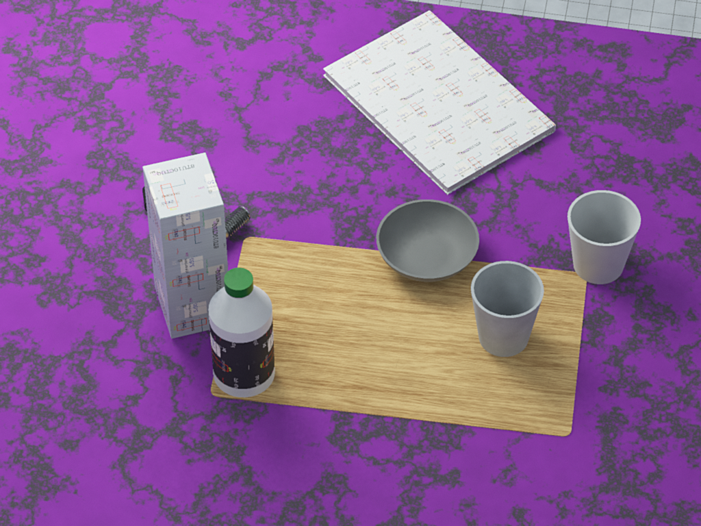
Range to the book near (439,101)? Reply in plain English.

Around 9.4 feet.

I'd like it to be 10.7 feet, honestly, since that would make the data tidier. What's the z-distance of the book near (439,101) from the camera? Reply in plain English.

About 9.4 feet from the camera.

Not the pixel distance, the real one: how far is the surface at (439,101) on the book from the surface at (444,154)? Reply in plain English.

approx 0.3 feet

